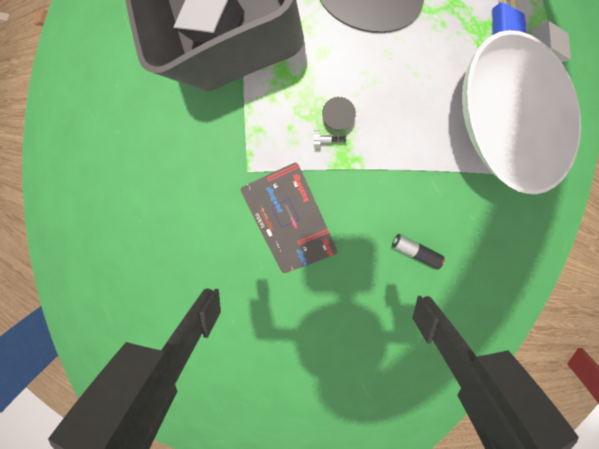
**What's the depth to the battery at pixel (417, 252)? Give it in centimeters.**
21.8 centimeters

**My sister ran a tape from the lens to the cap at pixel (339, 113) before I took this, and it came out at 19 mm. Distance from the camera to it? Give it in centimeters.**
About 19 centimeters, going by the photo. Is 19 mm a typo?

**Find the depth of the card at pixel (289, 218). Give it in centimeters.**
23.1 centimeters

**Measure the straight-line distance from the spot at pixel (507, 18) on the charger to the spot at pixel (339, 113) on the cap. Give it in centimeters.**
18.7 centimeters

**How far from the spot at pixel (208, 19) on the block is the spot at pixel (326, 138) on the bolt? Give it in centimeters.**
13 centimeters

